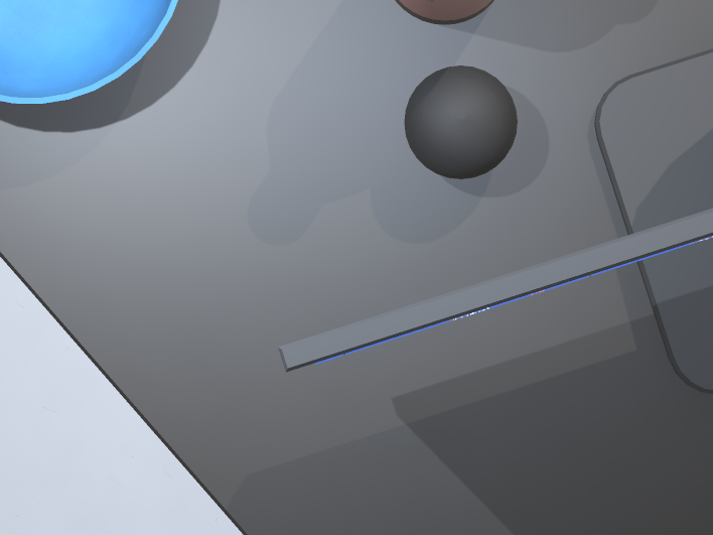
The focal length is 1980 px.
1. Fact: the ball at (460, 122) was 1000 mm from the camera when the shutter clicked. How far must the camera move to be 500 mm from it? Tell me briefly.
That would be 500 mm.
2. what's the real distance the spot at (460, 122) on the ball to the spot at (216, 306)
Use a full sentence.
The 3D distance between the spot at (460, 122) on the ball and the spot at (216, 306) comes to 170 mm.
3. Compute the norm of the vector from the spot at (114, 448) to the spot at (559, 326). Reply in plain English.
Straight-line distance, the spot at (114, 448) to the spot at (559, 326): 766 mm.
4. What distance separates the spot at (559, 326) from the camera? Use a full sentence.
The range from the camera to the spot at (559, 326) is 1055 mm.
